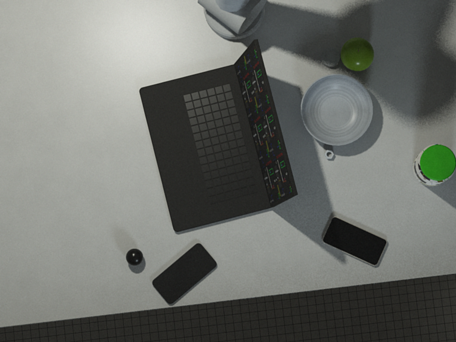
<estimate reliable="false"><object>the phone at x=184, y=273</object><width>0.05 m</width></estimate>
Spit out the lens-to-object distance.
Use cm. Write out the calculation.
True size ≈ 6.9 cm
Edge pixels: (174, 261), (193, 284)
Size in the image = √((193 − 174)² + (284 − 261)²) = 30 px
Focal length ≈ 1110 px
Distance from the camera = focal length × true size / size in the image = 1110 × 6.9 / 30 = 255.3 cm
